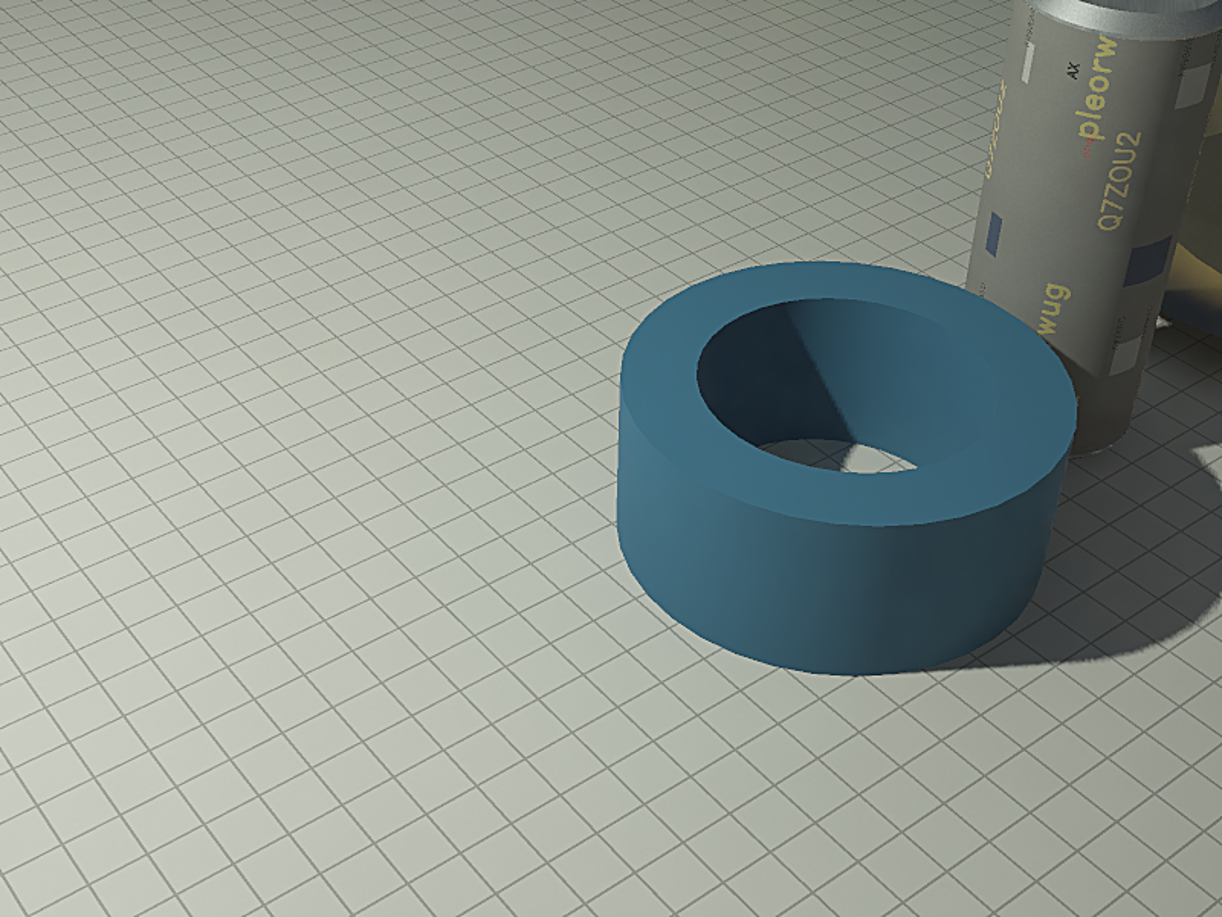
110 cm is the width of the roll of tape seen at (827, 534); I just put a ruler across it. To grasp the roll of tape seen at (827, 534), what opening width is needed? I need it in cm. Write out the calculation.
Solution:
110 cm can't be right, so I'll go by the picture.
Distance: about 41.4 cm
Edges: (618, 454), (1062, 482)
Apparent span = sqrt((1062 - 618)^2 + (482 - 454)^2) = 445 px
Focal length: about 1680 px
True span = distance * apparent span / focal length = 41.4 * 445 / 1680 = 11.0 cm
